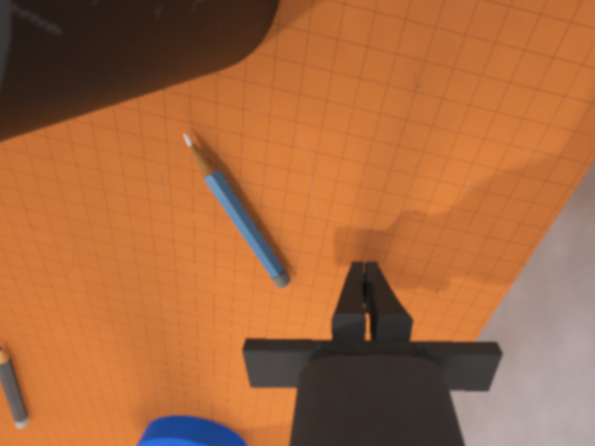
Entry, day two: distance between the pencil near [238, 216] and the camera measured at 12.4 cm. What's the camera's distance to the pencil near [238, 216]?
12.4 cm.
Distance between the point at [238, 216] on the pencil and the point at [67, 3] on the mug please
9.4 cm.
